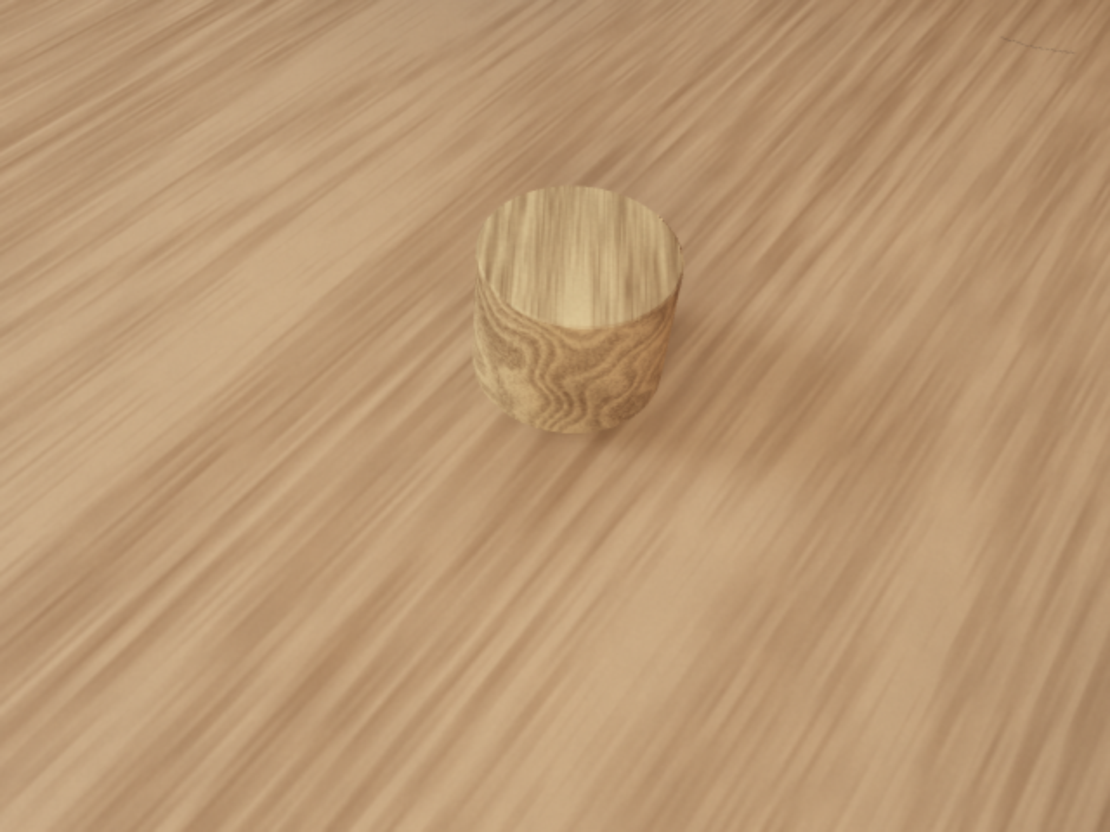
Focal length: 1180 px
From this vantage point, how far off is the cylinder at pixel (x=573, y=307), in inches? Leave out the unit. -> 7.8
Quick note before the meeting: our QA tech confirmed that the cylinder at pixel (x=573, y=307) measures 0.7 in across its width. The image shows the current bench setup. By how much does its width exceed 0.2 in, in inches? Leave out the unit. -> 0.5
